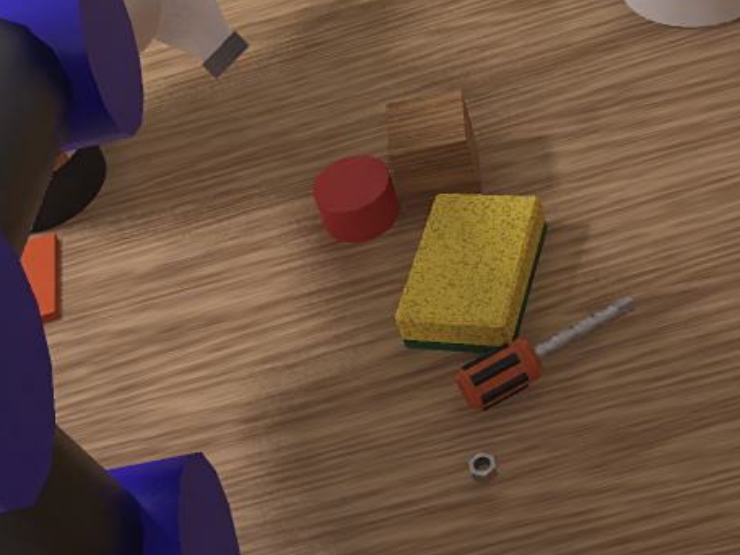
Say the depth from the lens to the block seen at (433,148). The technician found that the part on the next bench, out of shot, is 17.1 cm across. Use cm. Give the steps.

True span ≈ 5.1 cm
Opposite edges: (389, 158), (475, 140)
Apparent span = √((475 − 389)² + (158 − 140)²) = 88 px
Focal length ≈ 1630 px
Depth = focal length × true span ÷ apparent span = 1630 × 5.1 ÷ 88 = 94.5 cm
